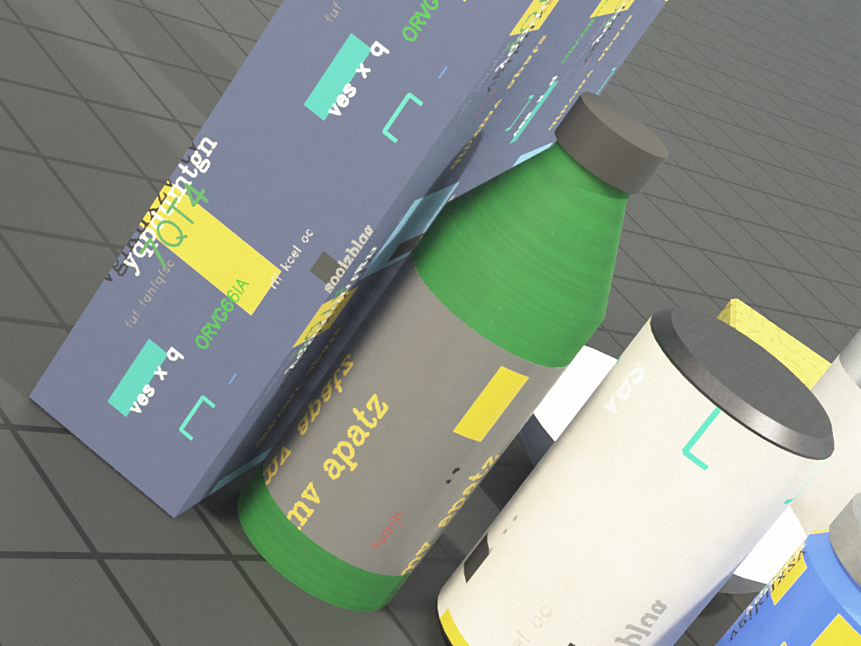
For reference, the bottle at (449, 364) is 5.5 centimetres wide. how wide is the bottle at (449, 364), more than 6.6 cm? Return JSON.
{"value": false}
